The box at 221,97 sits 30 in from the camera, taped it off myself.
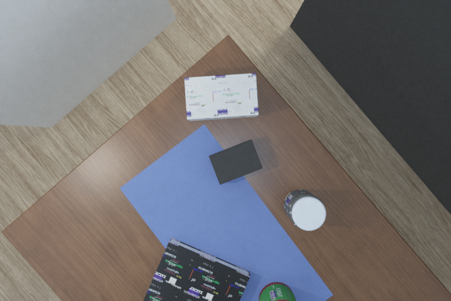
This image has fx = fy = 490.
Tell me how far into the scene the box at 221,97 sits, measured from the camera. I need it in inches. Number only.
30
